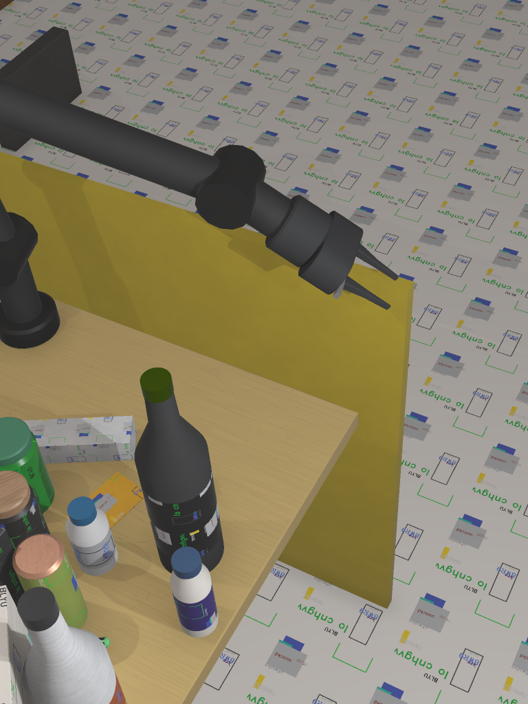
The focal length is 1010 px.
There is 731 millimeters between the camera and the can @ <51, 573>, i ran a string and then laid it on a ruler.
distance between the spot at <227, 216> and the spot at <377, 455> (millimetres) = 405
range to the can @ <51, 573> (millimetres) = 731
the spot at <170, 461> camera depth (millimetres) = 722
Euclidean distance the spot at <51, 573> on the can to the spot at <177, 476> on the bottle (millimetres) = 116
